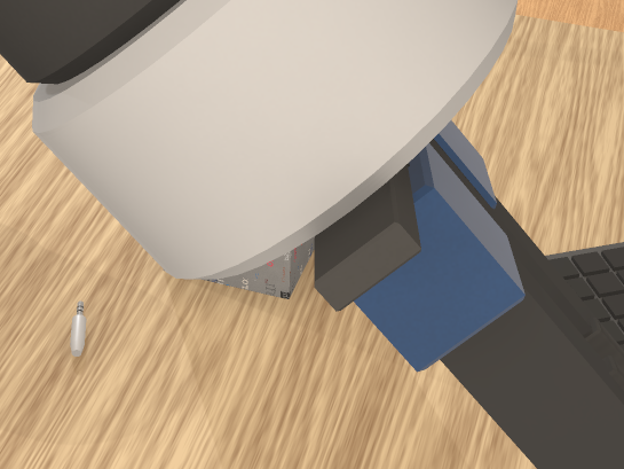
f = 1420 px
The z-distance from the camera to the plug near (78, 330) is 755 millimetres.
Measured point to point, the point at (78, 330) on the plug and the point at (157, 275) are 68 millimetres apart.
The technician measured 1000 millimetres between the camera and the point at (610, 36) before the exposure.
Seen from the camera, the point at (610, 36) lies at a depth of 1000 millimetres.
